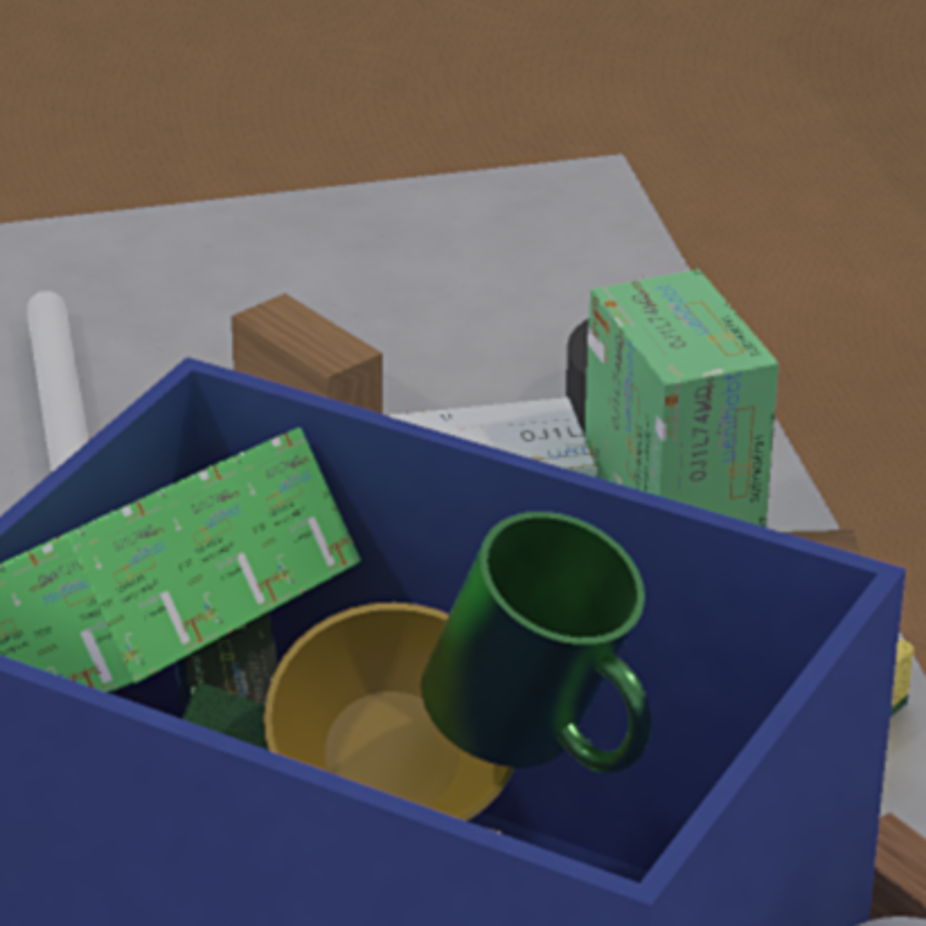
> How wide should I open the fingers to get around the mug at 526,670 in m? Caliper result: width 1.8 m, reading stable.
1.8 m can't be right. It looks like about 0.08 m.
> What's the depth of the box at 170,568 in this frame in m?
1.44 m
